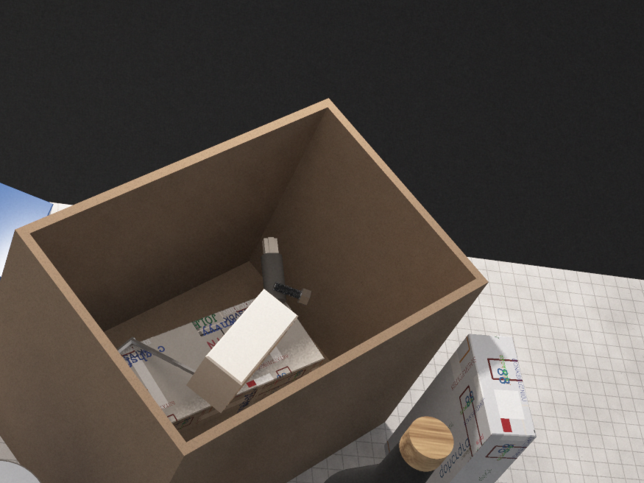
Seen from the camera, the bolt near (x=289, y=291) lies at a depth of 122 cm.
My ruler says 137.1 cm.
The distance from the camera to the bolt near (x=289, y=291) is 137.1 cm.
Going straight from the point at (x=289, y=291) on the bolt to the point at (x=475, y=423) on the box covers 23 cm.
